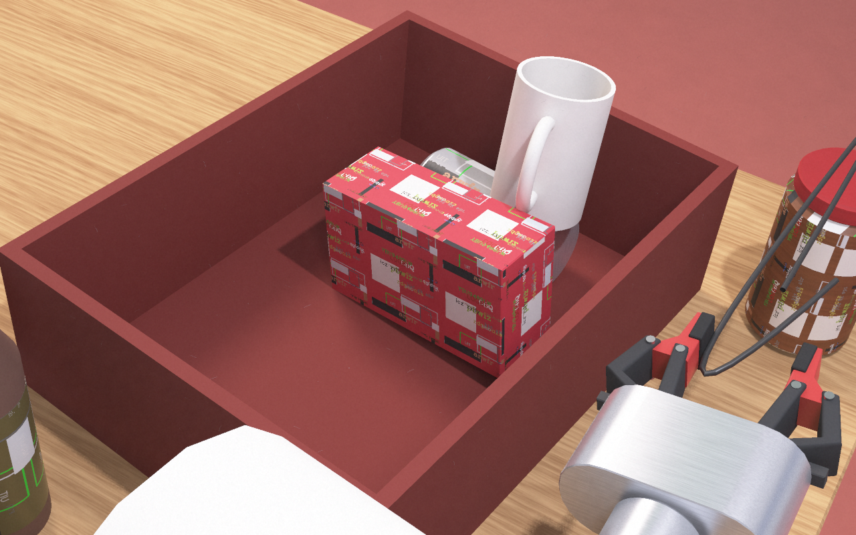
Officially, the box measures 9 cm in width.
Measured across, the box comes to 9 cm.
